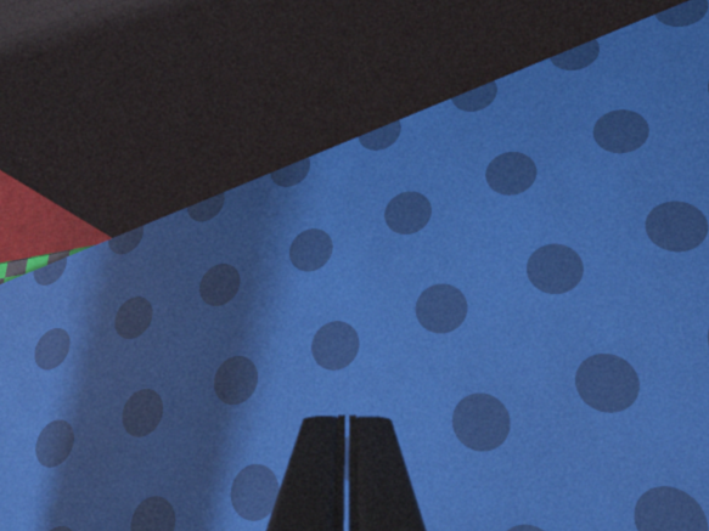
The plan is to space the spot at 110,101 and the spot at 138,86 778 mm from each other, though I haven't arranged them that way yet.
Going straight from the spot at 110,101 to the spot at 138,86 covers 38 mm.
